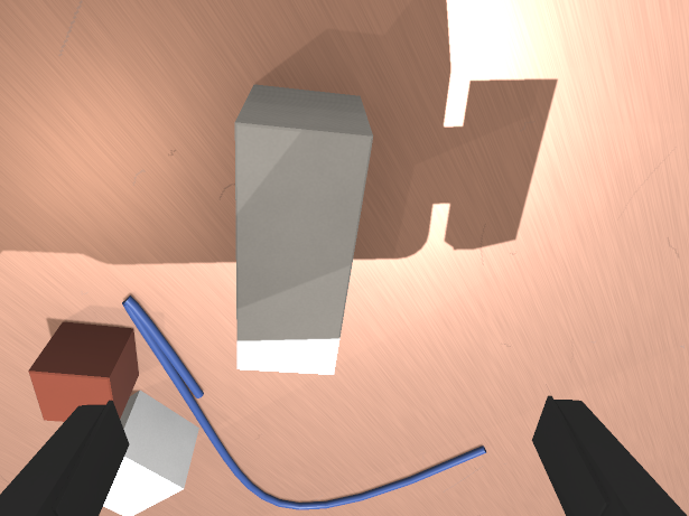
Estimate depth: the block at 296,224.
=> about 12.4 centimetres
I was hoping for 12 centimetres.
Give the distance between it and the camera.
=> about 12.4 centimetres
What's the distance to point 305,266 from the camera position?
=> about 13.2 centimetres
